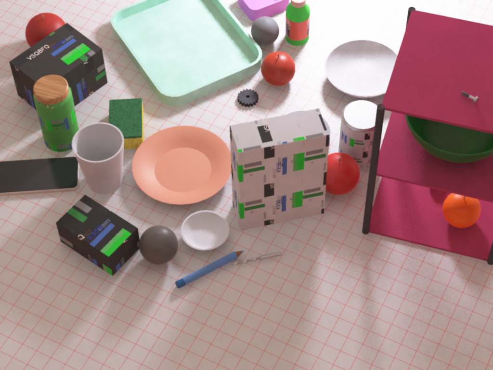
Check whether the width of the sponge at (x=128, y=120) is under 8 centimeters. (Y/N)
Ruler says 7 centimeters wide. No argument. Y
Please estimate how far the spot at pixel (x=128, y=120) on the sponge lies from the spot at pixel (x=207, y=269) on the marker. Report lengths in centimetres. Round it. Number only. 39
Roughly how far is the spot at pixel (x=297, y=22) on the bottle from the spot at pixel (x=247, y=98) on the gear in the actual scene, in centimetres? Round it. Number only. 21
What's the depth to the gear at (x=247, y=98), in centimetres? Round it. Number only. 237
